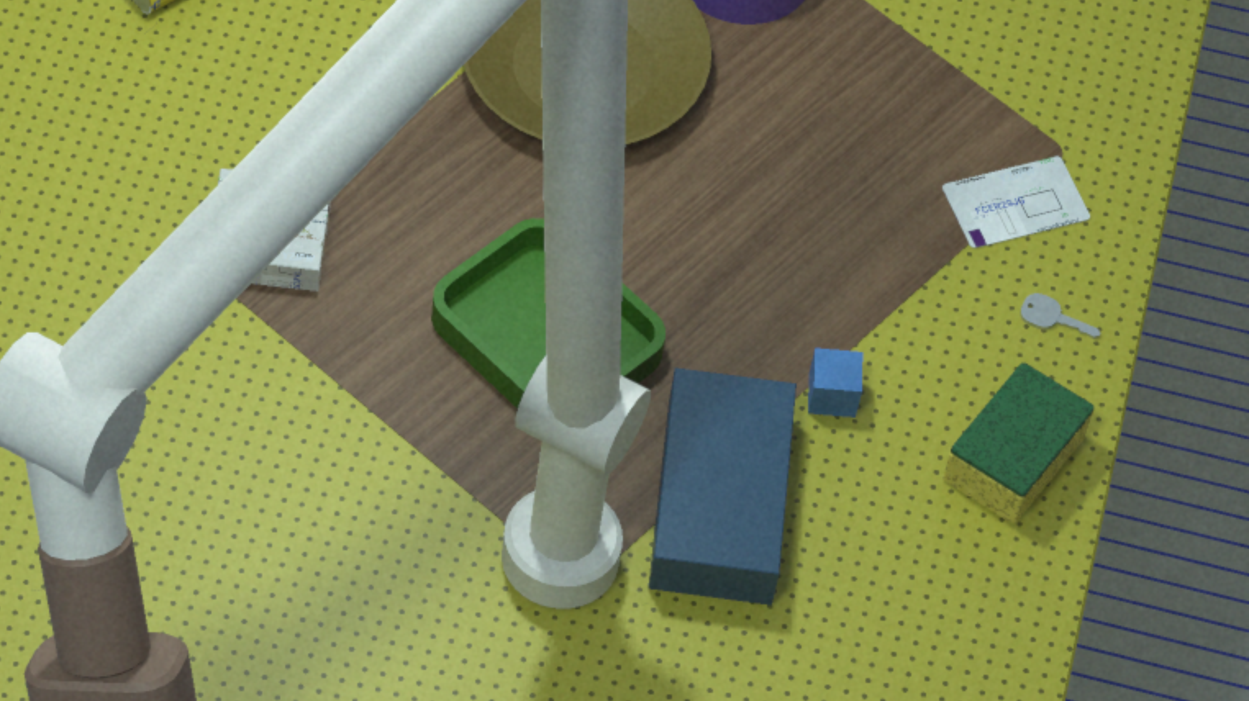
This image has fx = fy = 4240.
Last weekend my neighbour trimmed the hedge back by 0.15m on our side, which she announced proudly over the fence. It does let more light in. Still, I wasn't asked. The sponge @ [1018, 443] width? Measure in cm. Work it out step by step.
Distance: about 268.3 cm
Opposite edges: (981, 412), (1055, 472)
Span in pixels = sqrt((1055 - 981)^2 + (472 - 412)^2) = 95 px
True span = distance * span in pixels / focal length = 268.3 * 95 / 4240 = 6.0 cm
